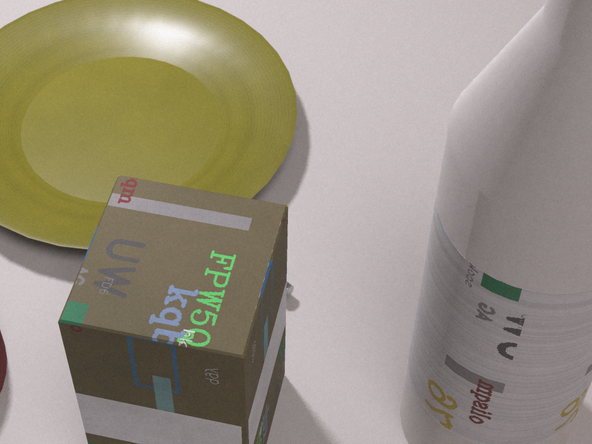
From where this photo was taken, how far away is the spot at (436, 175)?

0.631 m

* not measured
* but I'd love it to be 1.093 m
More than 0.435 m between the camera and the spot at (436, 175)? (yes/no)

yes

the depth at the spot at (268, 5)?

0.713 m

